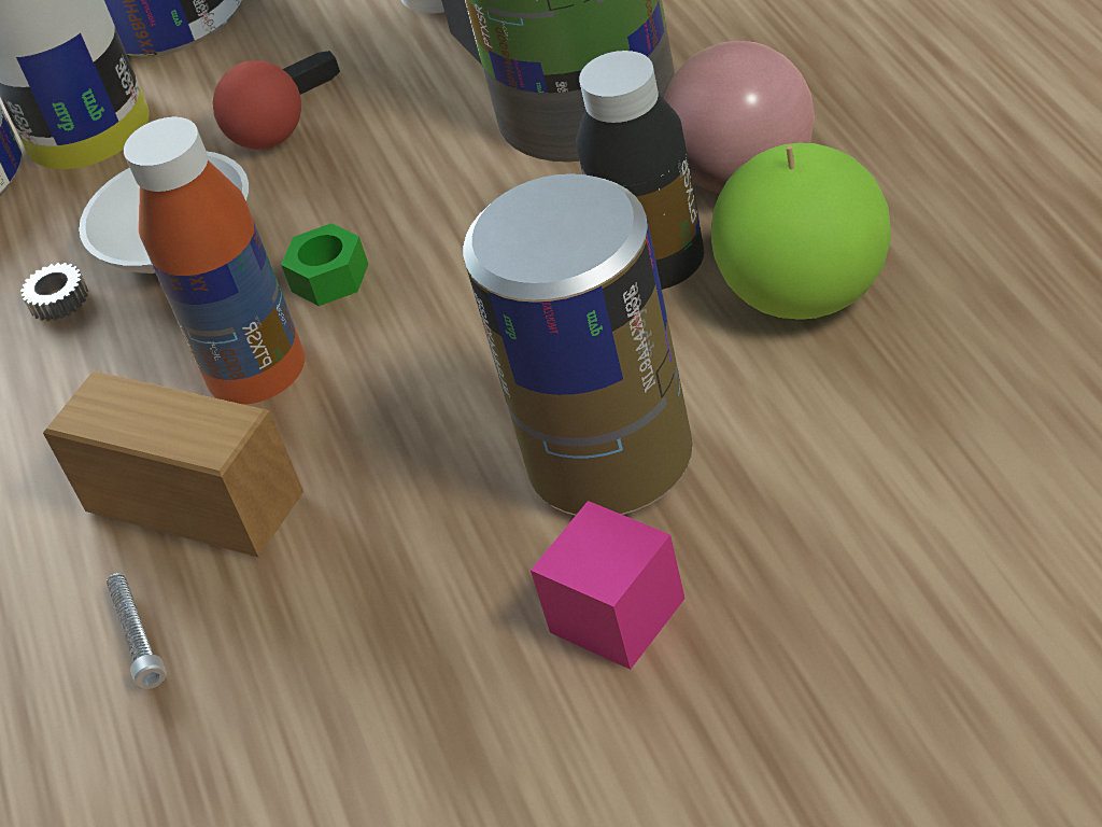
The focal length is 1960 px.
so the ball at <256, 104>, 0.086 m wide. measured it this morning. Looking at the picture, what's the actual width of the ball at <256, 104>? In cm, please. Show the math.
Physical size: about 8.6 cm (from the question)
So the width is 8.6 cm.
